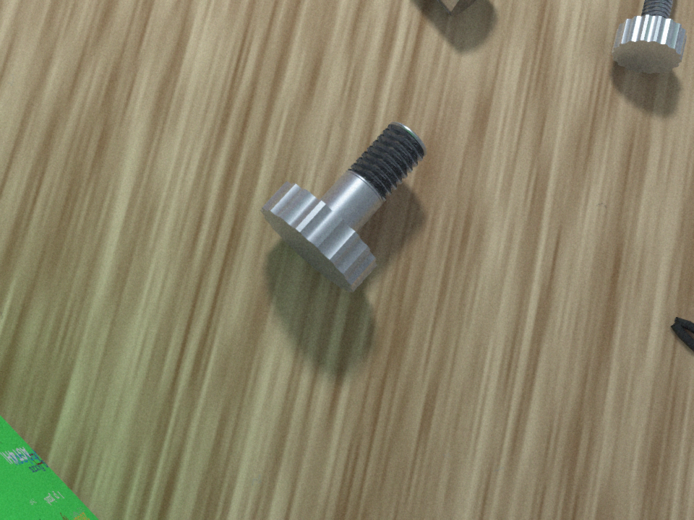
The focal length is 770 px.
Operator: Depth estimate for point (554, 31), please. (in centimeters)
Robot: 34.4 centimetres.
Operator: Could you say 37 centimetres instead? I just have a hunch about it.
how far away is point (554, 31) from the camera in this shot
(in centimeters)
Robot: About 34.4 centimetres.
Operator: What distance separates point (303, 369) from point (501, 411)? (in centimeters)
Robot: Approximately 8.3 centimetres.
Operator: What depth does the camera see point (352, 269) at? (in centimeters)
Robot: I'd estimate 28 centimetres.
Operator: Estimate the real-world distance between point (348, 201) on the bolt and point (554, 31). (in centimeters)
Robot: Roughly 13.5 centimetres.
